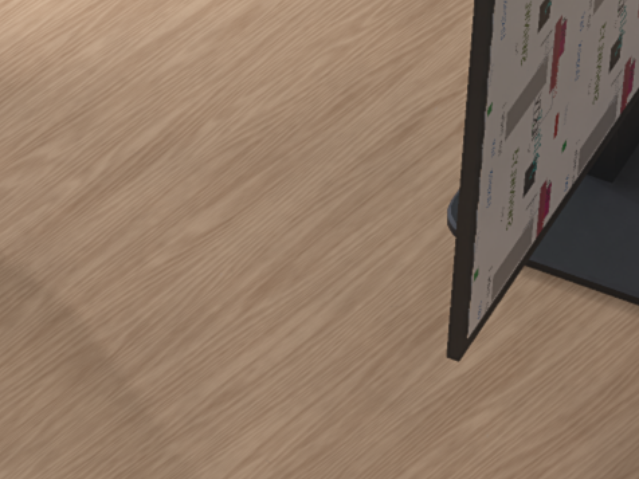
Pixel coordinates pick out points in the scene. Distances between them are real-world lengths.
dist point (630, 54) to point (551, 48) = 0.17 m
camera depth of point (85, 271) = 3.13 m
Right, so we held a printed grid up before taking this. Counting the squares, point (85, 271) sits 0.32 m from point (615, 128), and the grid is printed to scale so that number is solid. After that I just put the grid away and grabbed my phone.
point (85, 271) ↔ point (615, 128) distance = 0.32 m
